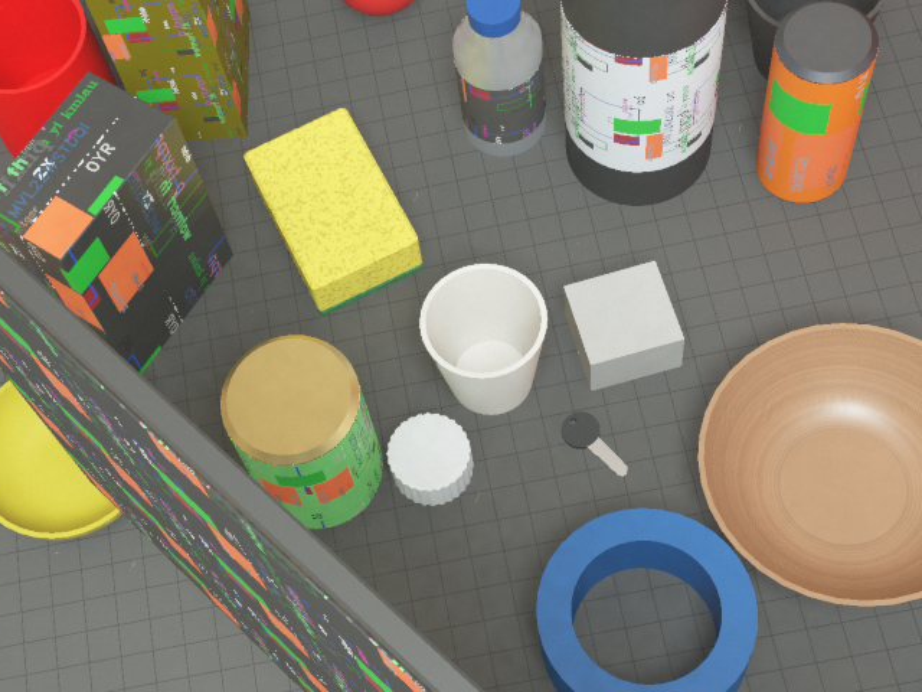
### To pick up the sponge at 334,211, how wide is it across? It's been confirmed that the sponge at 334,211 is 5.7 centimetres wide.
5.7 centimetres

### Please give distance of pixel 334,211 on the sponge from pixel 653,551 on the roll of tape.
21.9 centimetres

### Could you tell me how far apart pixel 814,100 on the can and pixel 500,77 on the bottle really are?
14 centimetres

